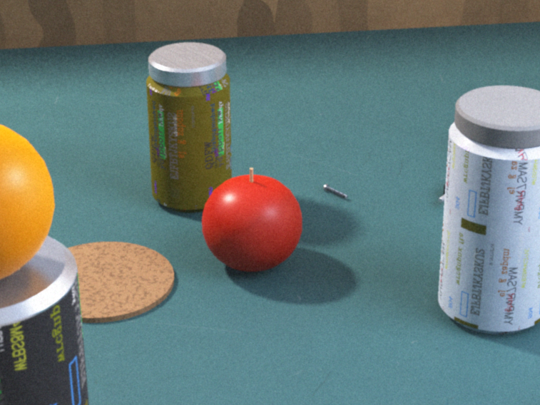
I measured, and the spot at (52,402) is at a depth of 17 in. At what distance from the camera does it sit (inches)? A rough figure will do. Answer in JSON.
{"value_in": 17}
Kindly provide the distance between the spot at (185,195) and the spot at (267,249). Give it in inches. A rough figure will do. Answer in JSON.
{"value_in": 4}
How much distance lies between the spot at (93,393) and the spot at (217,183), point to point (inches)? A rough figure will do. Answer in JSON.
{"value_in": 8}
